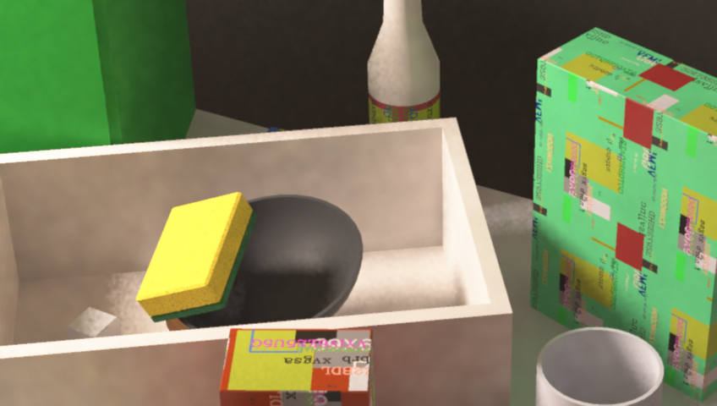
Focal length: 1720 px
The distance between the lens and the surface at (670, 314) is 126.5 cm.
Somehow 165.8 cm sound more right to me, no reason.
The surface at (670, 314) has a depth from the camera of 126.5 cm.
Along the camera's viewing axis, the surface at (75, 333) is 133 cm out.
